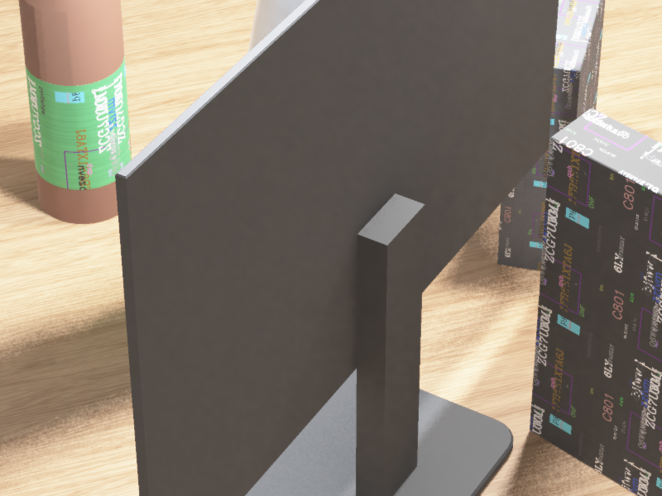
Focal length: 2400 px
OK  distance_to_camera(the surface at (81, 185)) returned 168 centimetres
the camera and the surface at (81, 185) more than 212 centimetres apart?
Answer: No.
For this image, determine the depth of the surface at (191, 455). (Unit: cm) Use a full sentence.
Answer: The surface at (191, 455) has a depth from the camera of 126 centimetres.
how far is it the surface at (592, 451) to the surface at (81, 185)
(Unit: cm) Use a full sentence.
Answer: In the real scene, the surface at (592, 451) and the surface at (81, 185) are separated by 42 centimetres, point to point.
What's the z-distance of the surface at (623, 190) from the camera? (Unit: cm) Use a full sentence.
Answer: The camera is separated from the surface at (623, 190) by 137 centimetres.
